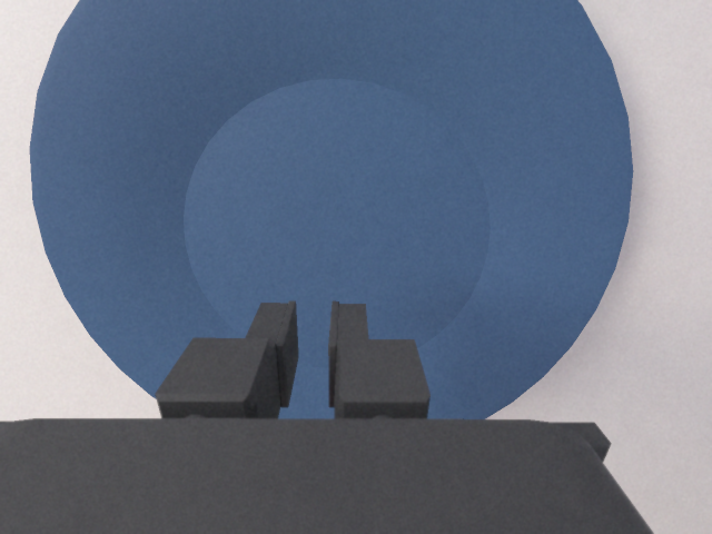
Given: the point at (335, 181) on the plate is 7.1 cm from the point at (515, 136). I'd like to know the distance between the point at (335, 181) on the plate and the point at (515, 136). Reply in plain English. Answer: 7.1 cm, as you mentioned.
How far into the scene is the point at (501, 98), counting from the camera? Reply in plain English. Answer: That's 12.8 cm.
